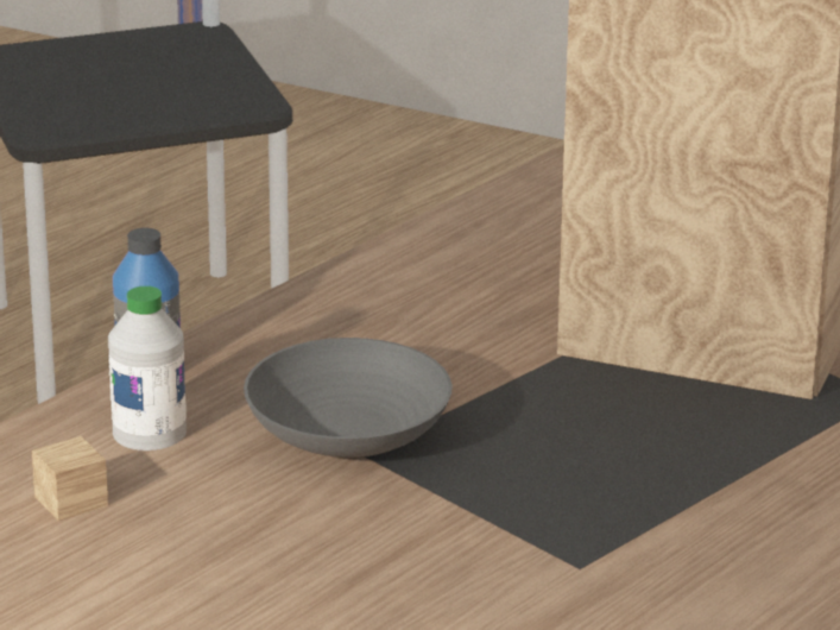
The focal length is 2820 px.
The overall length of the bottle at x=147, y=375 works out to 15 centimetres.
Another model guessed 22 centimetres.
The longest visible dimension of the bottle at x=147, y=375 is 15 centimetres.
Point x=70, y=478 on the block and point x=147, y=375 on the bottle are 13 centimetres apart.
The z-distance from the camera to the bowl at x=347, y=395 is 254 centimetres.
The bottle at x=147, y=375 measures 6 centimetres across.
